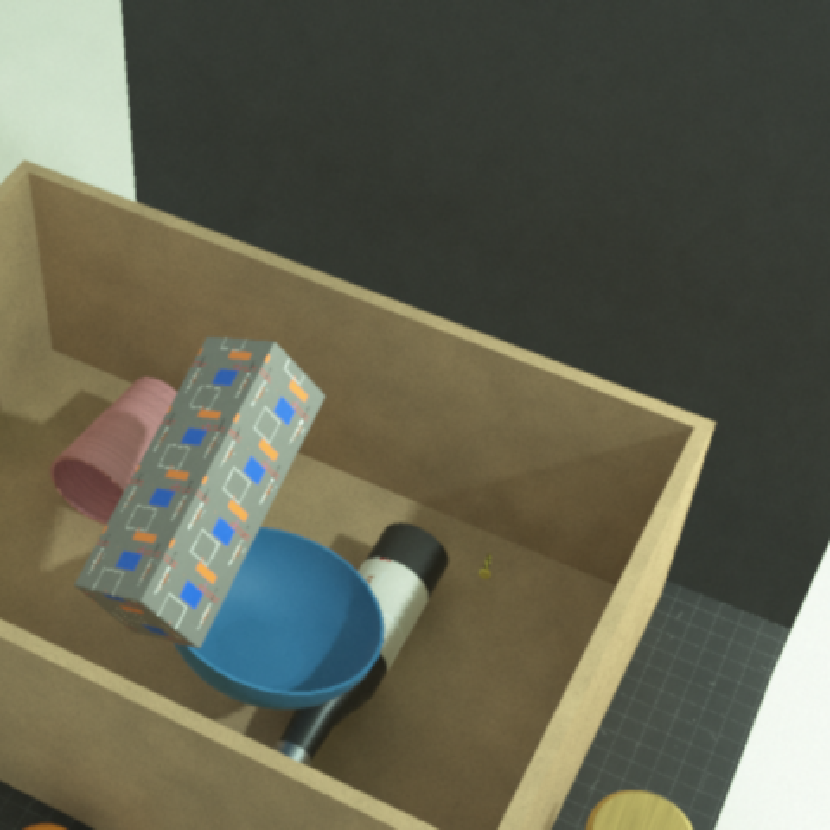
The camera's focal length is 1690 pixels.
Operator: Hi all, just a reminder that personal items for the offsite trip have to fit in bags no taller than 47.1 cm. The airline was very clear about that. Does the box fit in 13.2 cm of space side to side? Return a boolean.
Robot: True
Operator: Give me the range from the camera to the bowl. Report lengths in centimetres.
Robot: 130.1 cm.
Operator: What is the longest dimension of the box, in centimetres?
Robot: 22.5 cm.
